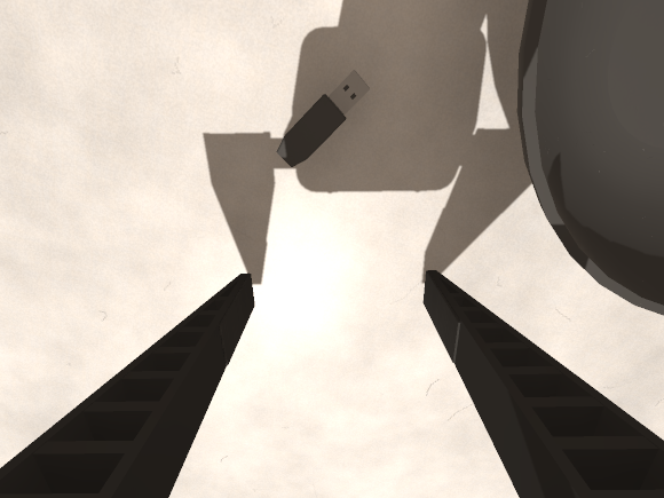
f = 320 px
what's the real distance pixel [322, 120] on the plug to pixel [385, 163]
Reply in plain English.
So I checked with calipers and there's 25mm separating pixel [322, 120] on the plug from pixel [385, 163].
Straight-line distance, pixel [322, 120] on the plug to pixel [385, 163]: 25mm.

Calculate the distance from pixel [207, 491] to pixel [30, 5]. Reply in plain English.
A string stretched from pixel [207, 491] to pixel [30, 5] would measure 206mm.

